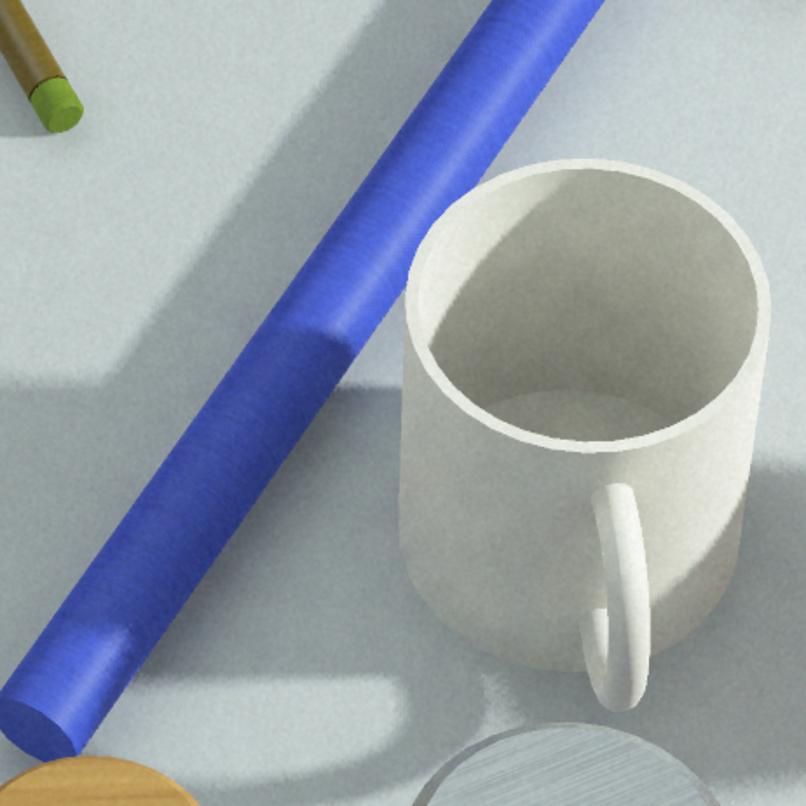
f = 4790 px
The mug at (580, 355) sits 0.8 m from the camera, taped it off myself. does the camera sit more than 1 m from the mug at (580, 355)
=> no
